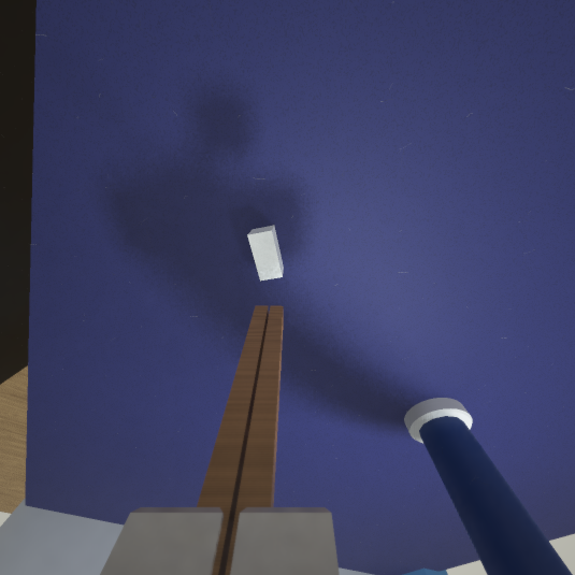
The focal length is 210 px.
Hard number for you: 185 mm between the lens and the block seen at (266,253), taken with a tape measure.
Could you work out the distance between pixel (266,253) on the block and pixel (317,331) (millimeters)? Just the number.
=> 123
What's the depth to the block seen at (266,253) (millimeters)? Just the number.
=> 185
